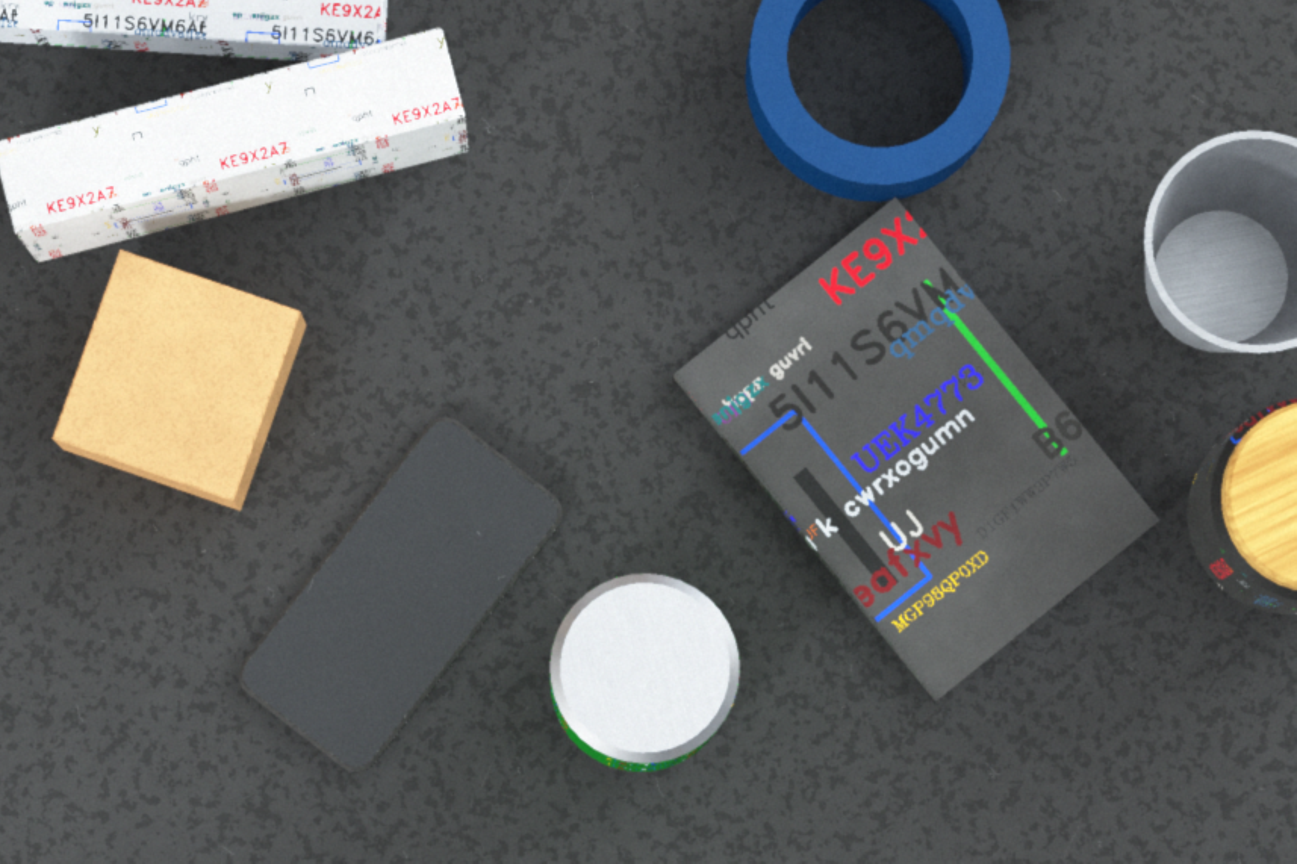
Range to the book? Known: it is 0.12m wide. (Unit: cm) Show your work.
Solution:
Actual span = 12.0 cm (given)
Edges: (803, 538), (1027, 357)
Apparent span = sqrt((1027 - 803)**2 + (538 - 357)**2) = 288 px
Focal length ~ 4980 px
Depth = focal length * actual span / apparent span = 4980 * 12.0 / 288 = 207.5 cm
